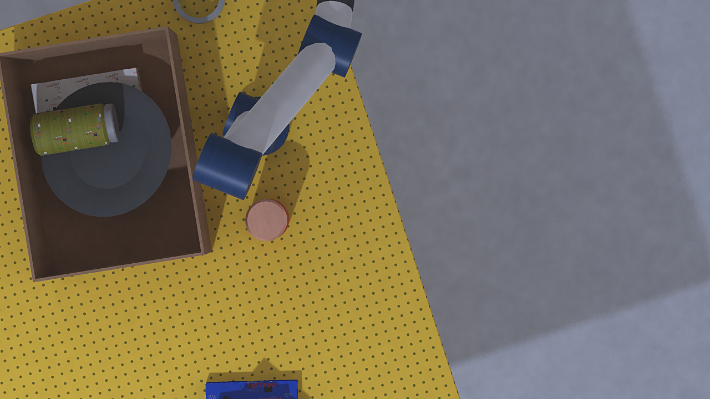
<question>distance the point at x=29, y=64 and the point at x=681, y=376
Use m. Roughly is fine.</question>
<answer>Around 1.8 metres</answer>
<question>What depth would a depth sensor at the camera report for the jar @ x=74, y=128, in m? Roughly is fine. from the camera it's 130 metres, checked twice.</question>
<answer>About 3.2 metres, going by the photo. Is 130 metres a typo?</answer>
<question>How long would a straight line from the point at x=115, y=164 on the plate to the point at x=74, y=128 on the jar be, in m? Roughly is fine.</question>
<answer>Around 0.1 metres</answer>
